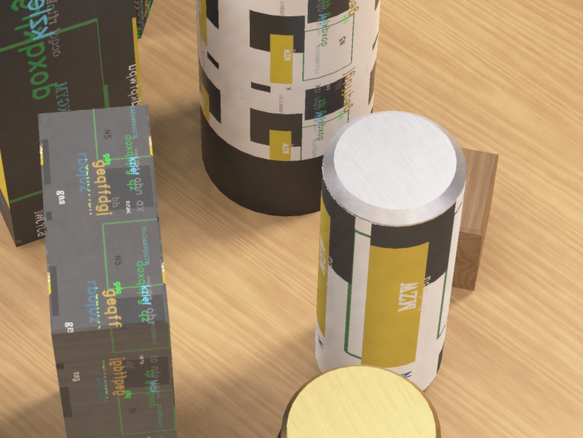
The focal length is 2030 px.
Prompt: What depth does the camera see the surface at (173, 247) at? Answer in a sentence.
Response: It's about 883 mm away.

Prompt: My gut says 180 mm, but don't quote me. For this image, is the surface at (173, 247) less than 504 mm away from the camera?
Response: no

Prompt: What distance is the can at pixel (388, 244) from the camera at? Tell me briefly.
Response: 741 mm from the camera.

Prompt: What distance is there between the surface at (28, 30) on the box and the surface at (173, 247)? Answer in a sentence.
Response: My estimate is 144 mm.

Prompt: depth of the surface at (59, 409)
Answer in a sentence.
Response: That's 835 mm.

